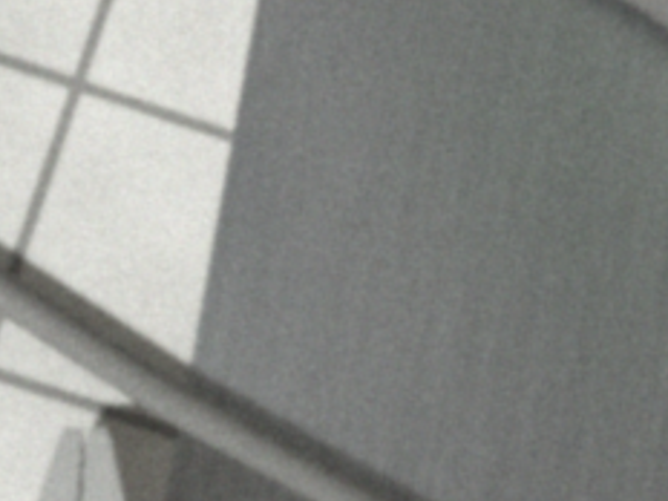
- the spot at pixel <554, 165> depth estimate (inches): 5.4
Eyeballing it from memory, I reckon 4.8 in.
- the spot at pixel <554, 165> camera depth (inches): 5.4
